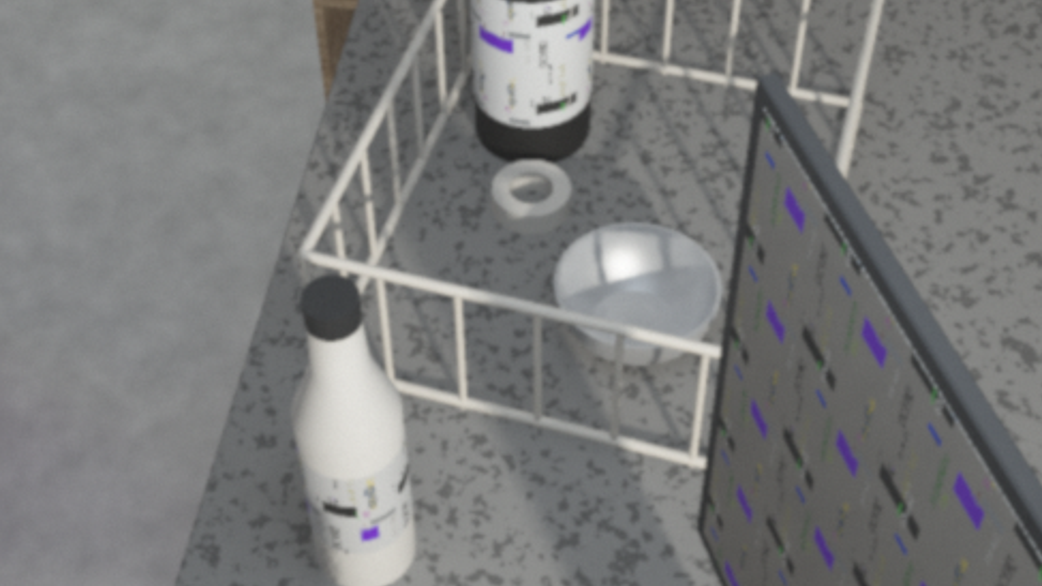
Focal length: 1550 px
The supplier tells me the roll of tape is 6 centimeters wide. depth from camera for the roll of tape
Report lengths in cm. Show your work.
Physical size ≈ 6.0 cm (your figure)
Edges: (493, 197), (570, 197)
Apparent size = 570 − 493 = 77 px
Depth = focal length × physical size / apparent size = 1550 × 6.0 / 77 = 120.8 cm
